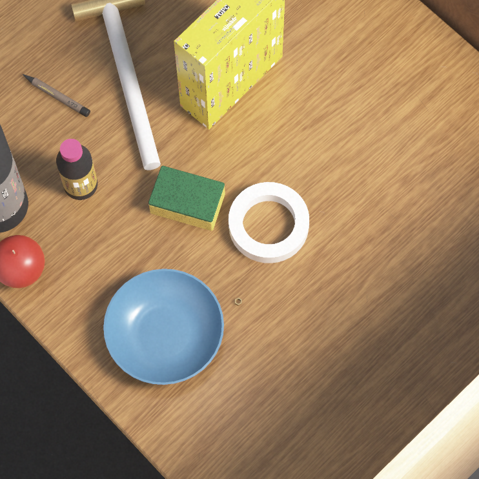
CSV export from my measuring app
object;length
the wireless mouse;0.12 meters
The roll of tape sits 2.1 meters from the camera.
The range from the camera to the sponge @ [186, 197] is 2.08 meters.
